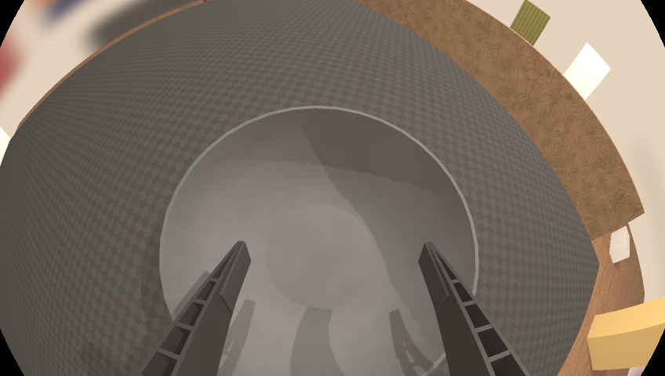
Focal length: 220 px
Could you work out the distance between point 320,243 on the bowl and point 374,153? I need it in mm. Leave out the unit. 82
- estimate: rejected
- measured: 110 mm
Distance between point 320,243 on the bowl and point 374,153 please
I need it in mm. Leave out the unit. 110
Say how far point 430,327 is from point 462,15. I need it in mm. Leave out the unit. 793
